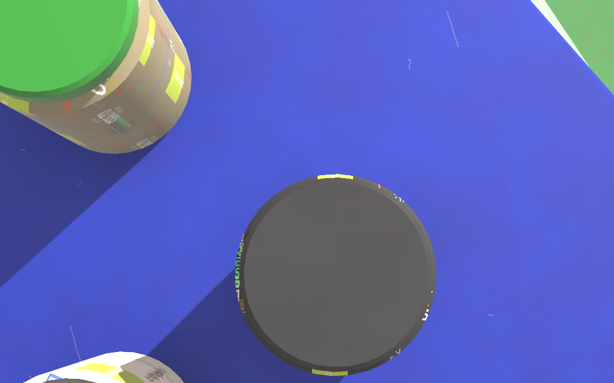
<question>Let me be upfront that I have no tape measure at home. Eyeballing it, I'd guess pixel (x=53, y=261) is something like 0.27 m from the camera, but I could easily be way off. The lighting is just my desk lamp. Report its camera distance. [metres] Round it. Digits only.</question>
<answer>0.52</answer>
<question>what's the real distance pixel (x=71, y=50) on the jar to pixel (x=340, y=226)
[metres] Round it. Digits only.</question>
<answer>0.12</answer>
